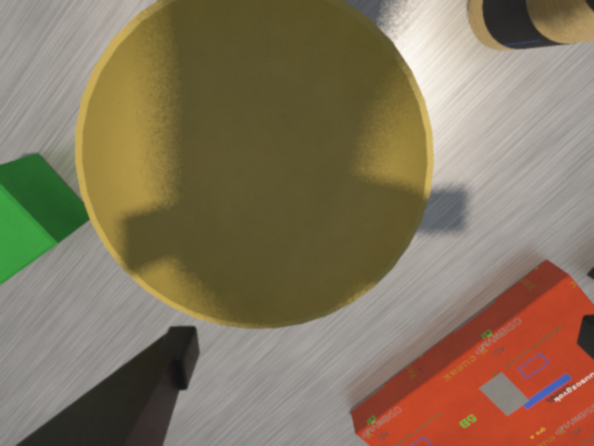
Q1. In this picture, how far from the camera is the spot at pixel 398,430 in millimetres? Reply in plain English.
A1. The camera sees the spot at pixel 398,430 at a depth of 267 millimeters.

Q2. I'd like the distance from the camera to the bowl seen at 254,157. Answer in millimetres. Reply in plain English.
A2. The range from the camera to the bowl seen at 254,157 is 222 millimeters.

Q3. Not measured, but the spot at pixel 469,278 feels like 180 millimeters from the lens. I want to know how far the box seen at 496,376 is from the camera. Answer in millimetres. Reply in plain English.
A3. The camera sees the box seen at 496,376 at a depth of 255 millimeters.

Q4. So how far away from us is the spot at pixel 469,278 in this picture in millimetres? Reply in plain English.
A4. In camera coordinates, the spot at pixel 469,278 has a depth of 256 millimeters.

